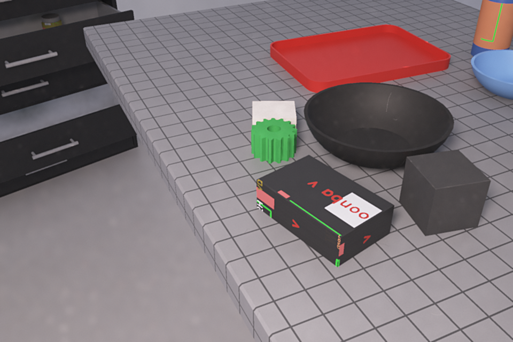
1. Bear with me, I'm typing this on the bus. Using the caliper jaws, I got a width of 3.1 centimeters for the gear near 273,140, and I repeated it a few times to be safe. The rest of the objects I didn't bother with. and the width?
3.1 centimeters.
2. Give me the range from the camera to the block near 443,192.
Roughly 29.6 centimeters.
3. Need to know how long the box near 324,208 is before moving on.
Roughly 7.2 centimeters.
